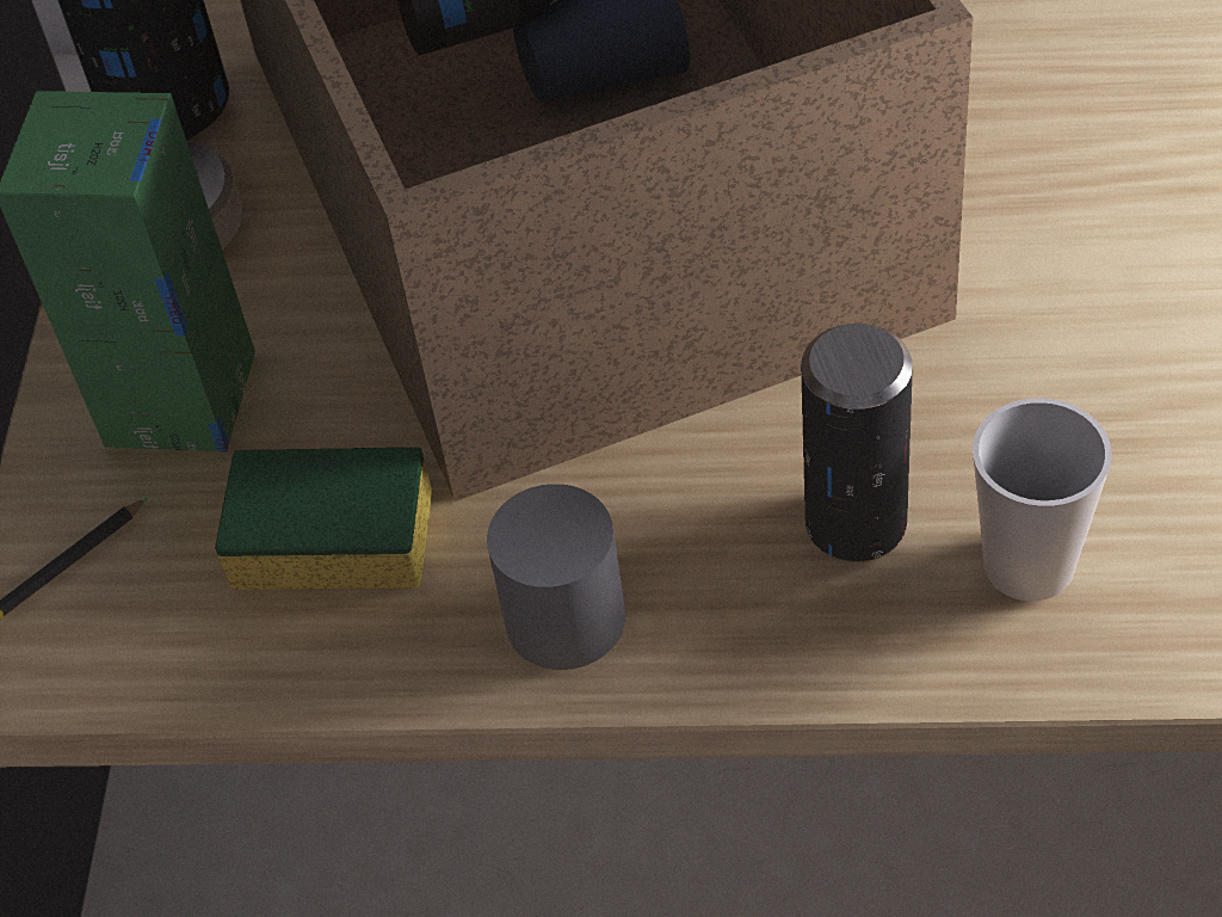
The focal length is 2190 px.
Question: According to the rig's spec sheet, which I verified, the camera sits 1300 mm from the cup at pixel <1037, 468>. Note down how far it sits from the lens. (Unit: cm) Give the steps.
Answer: Depth = 130.0 cm (given)
There's nothing to calculate: the depth is 130.0 cm.
